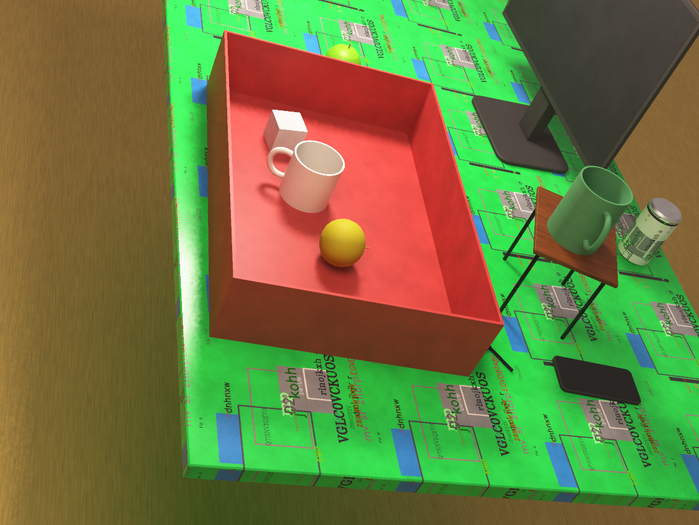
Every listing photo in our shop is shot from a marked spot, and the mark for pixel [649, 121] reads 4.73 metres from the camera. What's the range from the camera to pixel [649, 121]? 4.73 metres
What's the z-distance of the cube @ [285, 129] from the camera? about 1.99 metres
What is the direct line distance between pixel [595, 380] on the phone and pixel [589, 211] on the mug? about 0.34 metres
